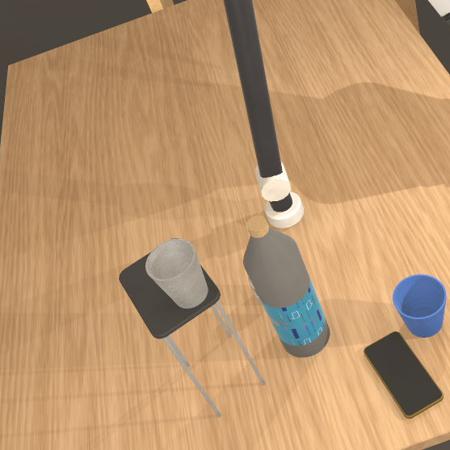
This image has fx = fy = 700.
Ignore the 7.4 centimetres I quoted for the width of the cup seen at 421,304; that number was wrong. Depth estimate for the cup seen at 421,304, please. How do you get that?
Physical size ≈ 8.4 cm
Opposite edges: (395, 306), (444, 306)
Size in the image = 444 - 395 = 49 px
Depth = focal length * physical size / size in the image = 700 * 8.4 / 49 = 120.0 cm
